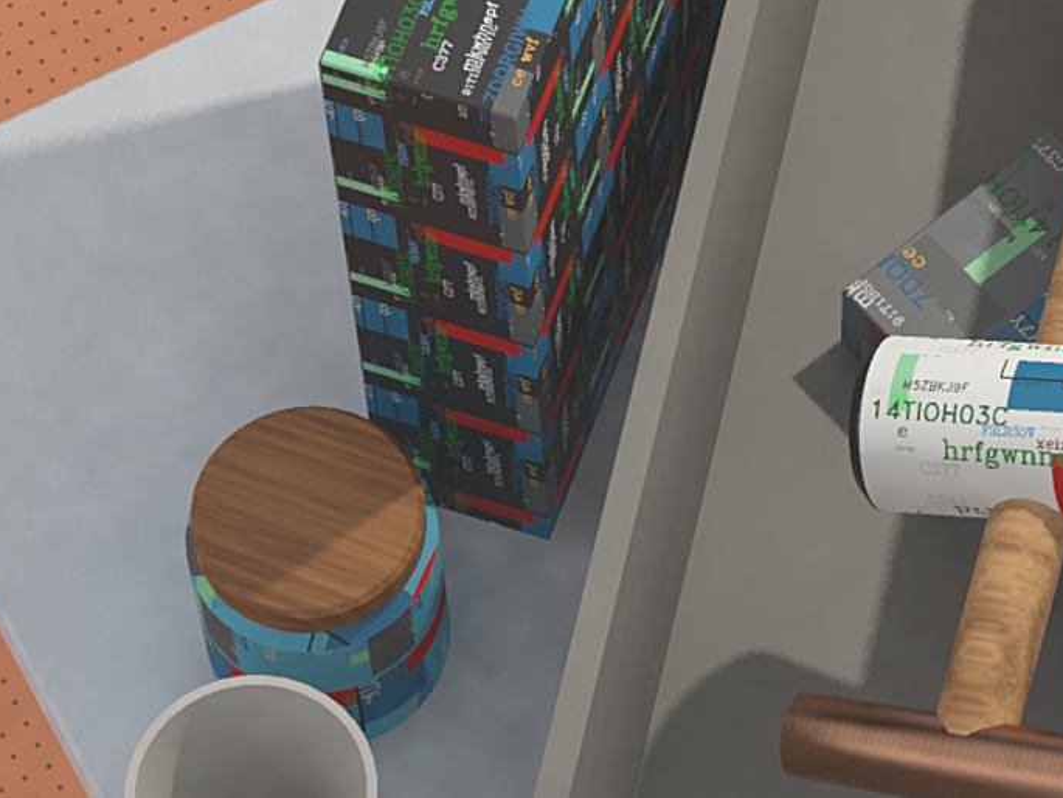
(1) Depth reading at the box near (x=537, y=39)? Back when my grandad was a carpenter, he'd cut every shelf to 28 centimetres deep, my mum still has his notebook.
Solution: 156 centimetres
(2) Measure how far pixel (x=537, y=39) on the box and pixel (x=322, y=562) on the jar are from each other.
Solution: 21 centimetres
